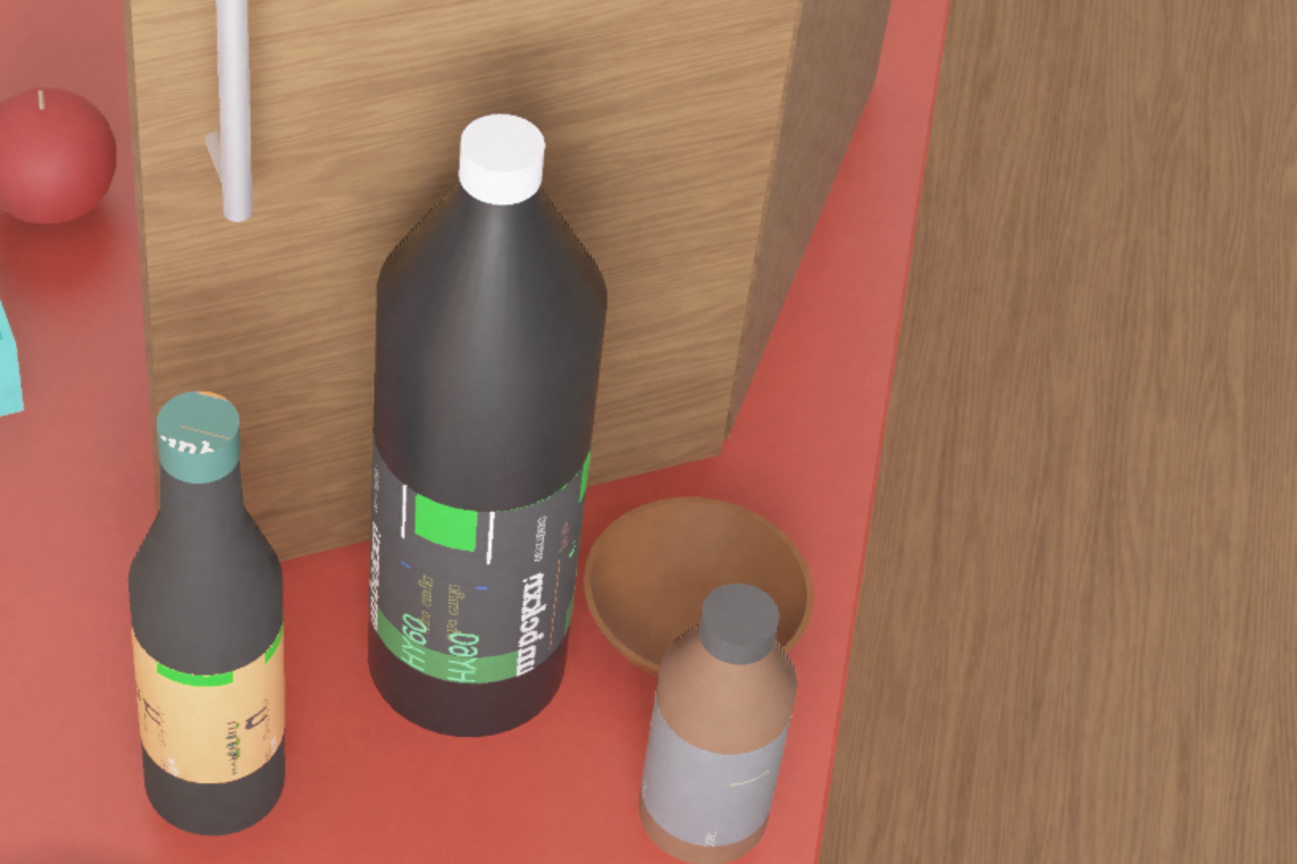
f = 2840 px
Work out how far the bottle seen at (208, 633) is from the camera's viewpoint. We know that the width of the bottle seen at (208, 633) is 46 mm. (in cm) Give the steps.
Real span ≈ 4.6 cm (your figure)
Edges: (130, 617), (283, 610)
Span in pixels = √((283 − 130)² + (617 − 610)²) = 153 px
Depth = focal length × real span / span in pixels = 2840 × 4.6 / 153 = 85.4 cm
